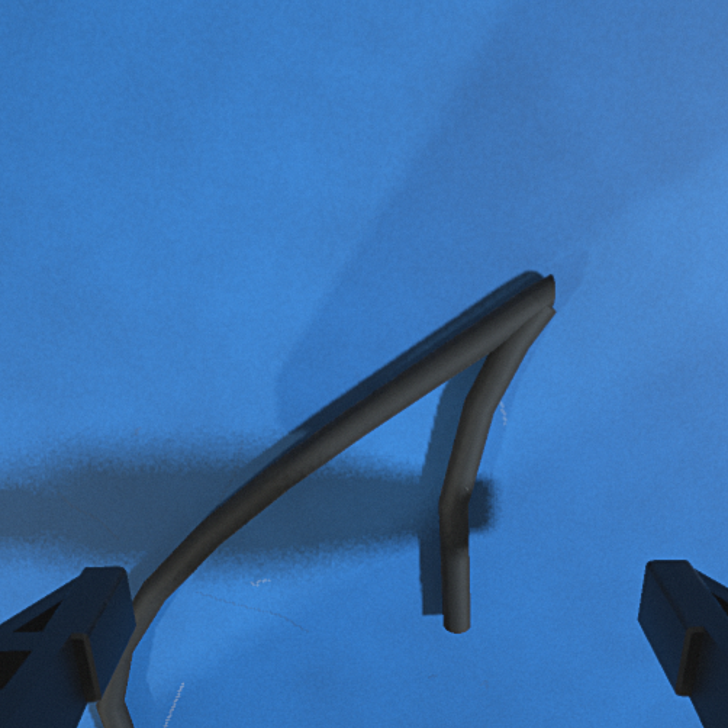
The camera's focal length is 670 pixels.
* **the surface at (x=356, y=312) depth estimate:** 0.114 metres
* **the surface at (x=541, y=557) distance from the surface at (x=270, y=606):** 0.055 metres
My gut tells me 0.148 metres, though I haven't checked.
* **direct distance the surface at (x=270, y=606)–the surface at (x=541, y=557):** 0.055 metres
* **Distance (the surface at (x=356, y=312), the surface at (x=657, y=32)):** 0.062 metres
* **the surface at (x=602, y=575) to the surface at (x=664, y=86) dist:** 0.089 metres
